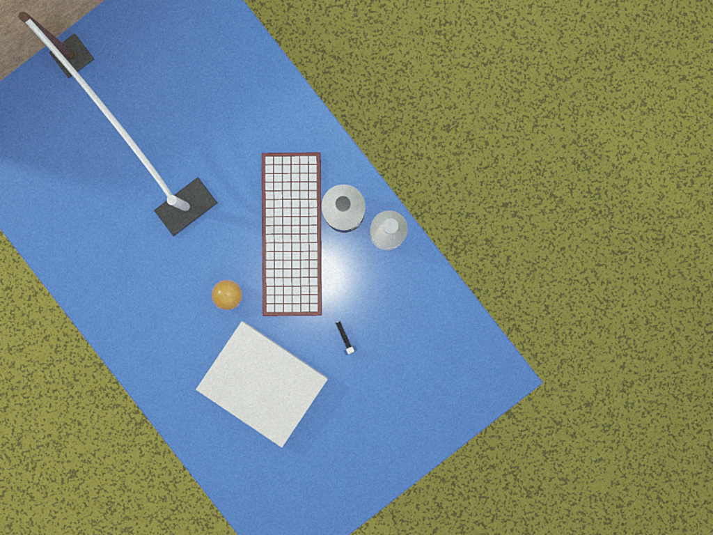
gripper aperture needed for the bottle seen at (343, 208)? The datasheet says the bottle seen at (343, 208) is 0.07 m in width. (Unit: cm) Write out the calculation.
Physical size ≈ 7.0 cm (as stated)
Answer: 7.0 cm
